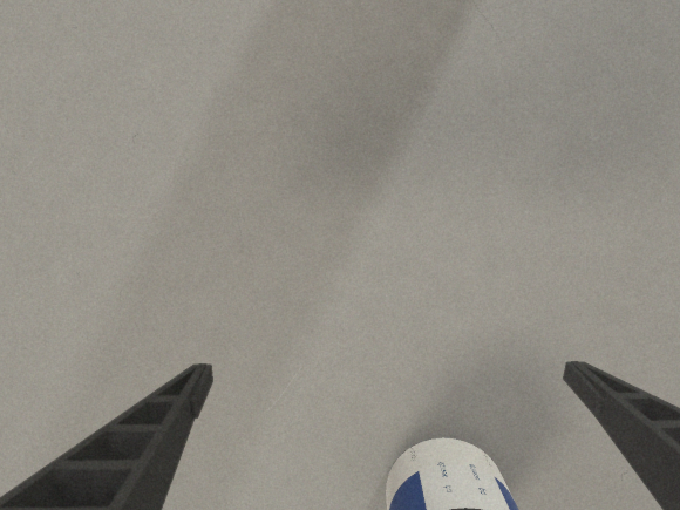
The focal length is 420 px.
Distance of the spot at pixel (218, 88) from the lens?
~0.225 meters
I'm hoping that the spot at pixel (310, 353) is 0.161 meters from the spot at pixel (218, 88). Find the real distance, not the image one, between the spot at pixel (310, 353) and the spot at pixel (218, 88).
~0.154 meters
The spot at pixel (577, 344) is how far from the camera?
~0.231 meters
